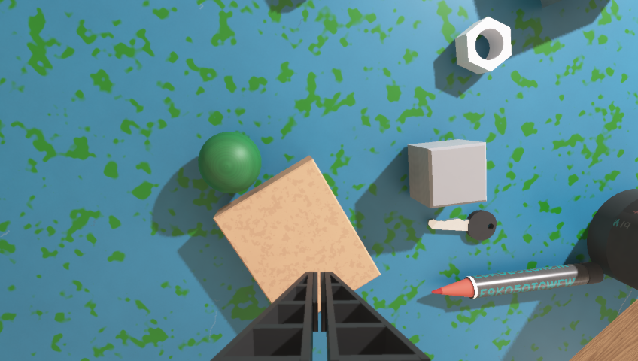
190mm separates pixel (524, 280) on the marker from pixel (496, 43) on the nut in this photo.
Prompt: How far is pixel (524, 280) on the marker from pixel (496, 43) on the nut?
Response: I'll go with the given 190mm.

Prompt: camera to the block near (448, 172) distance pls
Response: It's 249mm away.

